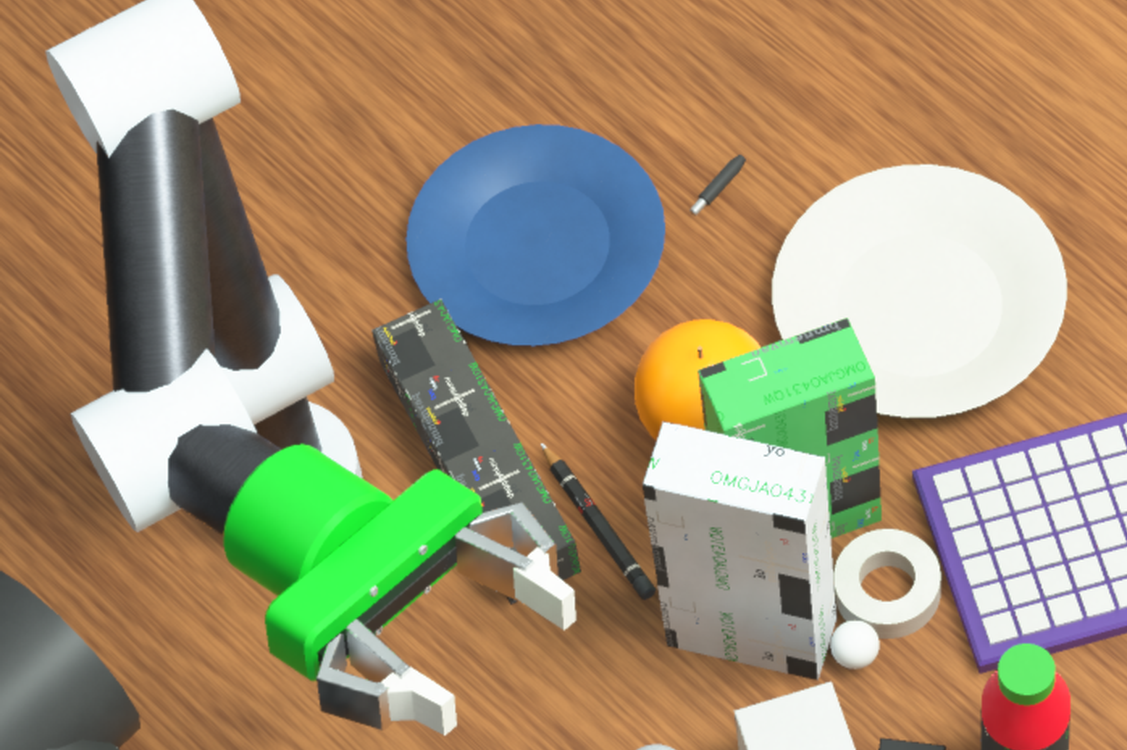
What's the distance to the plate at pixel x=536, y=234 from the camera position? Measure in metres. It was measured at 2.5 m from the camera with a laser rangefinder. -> 2.5 m
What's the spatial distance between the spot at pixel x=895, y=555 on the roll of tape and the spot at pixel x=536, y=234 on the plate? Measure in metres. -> about 0.31 m
